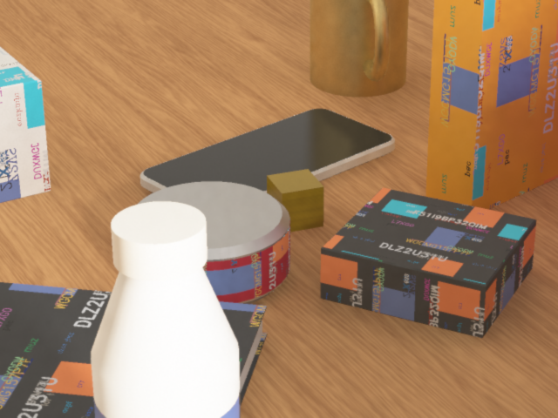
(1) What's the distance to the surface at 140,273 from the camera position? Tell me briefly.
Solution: It's 44 centimetres away.
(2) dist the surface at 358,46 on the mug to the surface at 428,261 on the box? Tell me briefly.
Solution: It's about 28.8 centimetres.
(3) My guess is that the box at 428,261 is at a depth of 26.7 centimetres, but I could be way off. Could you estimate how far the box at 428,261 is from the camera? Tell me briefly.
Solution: It's about 68.8 centimetres away.
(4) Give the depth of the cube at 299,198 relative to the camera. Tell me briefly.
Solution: It's roughly 77.4 centimetres from the lens.
